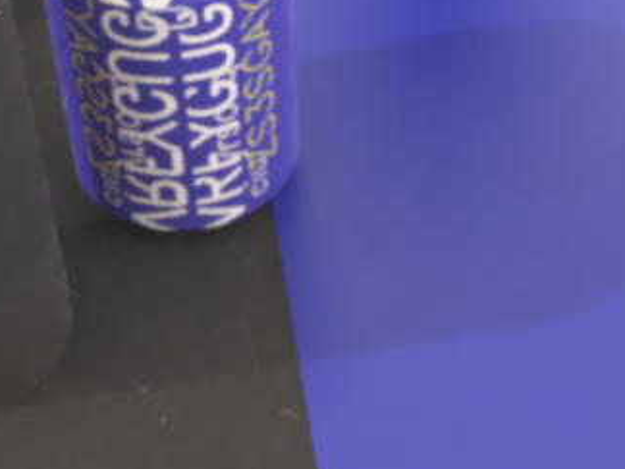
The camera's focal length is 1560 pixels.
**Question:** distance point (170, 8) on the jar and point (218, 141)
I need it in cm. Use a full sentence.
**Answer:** The vector from point (170, 8) on the jar to point (218, 141) has a length of 5 centimetres.

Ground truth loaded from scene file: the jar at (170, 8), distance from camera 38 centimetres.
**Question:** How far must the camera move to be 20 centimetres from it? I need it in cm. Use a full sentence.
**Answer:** Going by the figure you gave, it's 18 centimetres.

